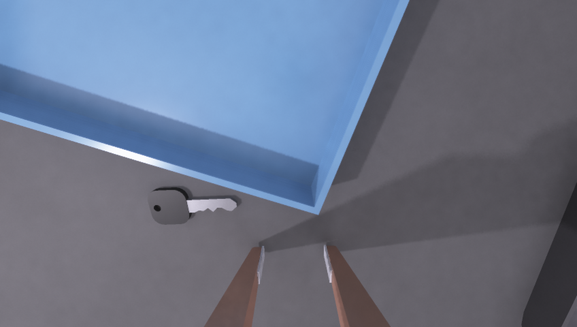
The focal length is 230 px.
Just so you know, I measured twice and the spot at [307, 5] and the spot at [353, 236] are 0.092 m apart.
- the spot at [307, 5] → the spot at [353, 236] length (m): 0.092
